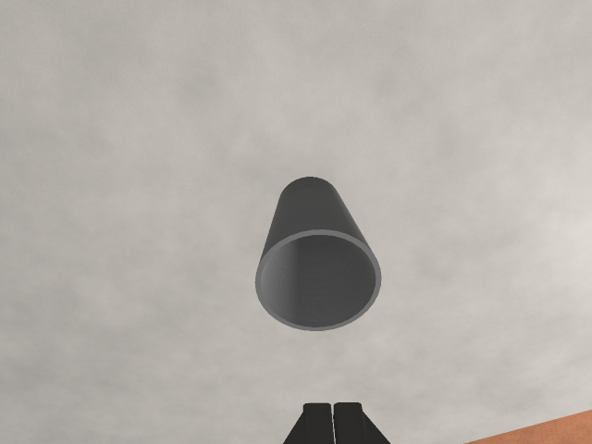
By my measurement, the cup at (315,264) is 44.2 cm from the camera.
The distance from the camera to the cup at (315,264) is 44.2 cm.
